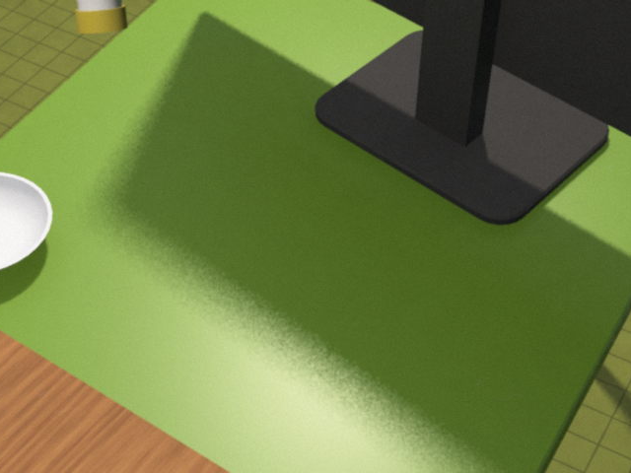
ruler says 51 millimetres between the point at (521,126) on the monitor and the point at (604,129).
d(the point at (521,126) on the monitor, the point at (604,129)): 51 millimetres
